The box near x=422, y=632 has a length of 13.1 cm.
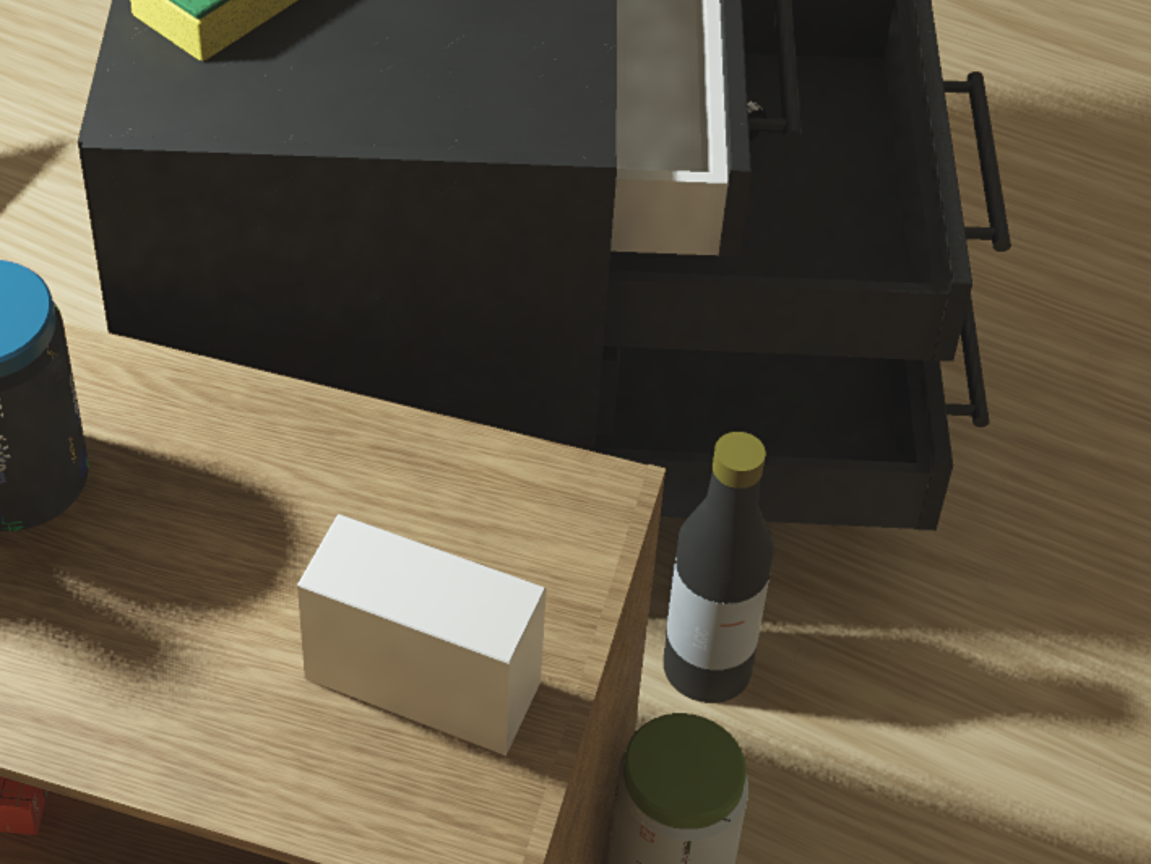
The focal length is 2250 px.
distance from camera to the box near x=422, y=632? 107.8 cm
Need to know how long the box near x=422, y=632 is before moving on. 13.1 cm
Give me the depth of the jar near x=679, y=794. 128.9 cm
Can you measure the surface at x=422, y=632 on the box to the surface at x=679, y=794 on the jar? 29.1 cm
